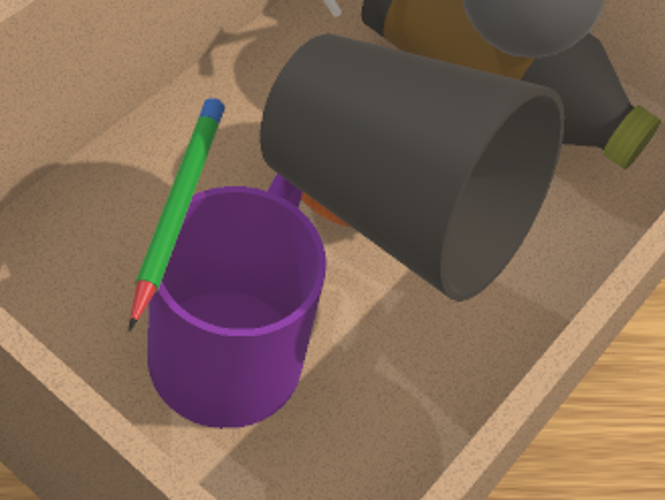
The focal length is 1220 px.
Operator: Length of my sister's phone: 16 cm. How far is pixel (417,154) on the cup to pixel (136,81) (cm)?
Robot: About 20.8 cm.
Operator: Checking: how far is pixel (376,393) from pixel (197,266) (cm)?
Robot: About 9.7 cm.
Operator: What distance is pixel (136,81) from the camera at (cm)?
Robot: About 59 cm.
